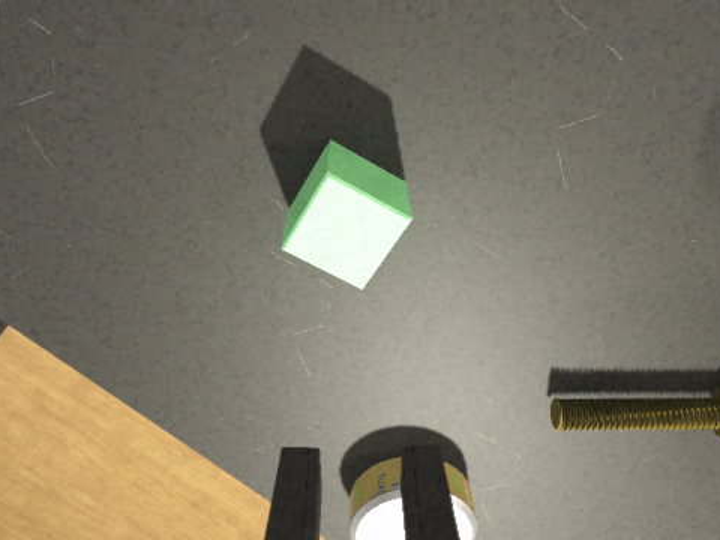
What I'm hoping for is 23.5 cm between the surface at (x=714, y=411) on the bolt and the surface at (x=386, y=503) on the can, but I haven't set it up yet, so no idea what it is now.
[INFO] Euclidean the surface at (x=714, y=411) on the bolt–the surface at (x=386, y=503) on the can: 20.9 cm.
